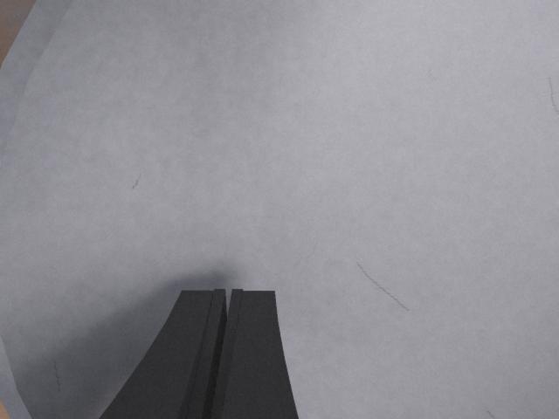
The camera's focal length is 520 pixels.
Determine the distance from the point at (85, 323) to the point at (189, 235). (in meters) 0.023 metres
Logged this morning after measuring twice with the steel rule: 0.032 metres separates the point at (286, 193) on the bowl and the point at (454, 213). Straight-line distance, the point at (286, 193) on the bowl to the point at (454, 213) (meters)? 0.032 metres
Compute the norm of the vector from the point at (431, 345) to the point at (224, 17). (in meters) 0.078 metres
